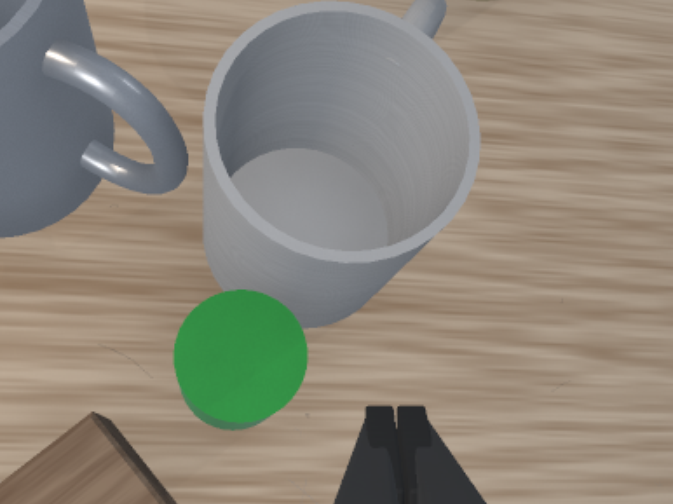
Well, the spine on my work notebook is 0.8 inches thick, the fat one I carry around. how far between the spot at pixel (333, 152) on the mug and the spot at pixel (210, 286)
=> approx. 2.7 inches
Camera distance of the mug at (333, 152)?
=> approx. 11.7 inches
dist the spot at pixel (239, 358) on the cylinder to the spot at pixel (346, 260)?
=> approx. 2.1 inches
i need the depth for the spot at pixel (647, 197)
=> approx. 12.7 inches
